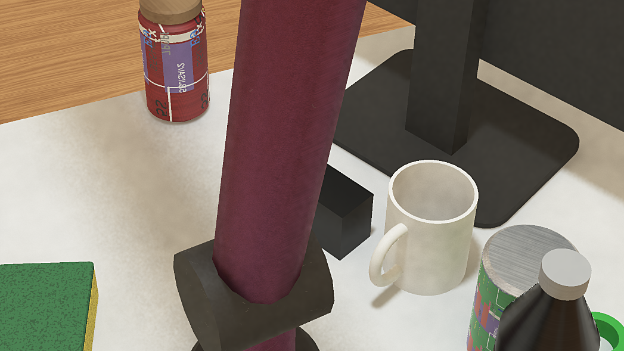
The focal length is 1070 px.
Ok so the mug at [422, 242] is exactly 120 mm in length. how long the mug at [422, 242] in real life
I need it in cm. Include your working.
Physical size = 12.0 cm (as stated)
No estimate is needed, so the answer is 12.0 cm.
